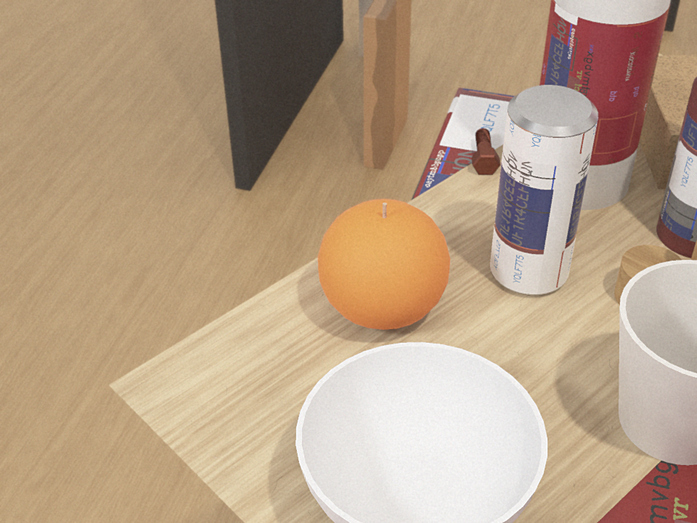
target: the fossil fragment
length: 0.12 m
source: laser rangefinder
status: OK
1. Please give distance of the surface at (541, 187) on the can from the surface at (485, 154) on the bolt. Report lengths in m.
0.157 m
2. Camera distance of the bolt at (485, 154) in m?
0.747 m
